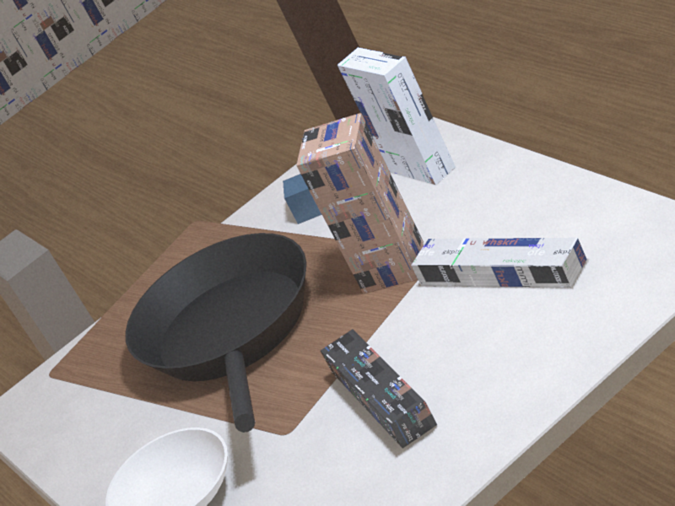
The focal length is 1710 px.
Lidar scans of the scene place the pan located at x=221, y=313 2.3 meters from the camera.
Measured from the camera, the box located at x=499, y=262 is 2.08 meters away.
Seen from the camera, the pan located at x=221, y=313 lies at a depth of 2.3 meters.
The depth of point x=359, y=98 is 2.34 meters.
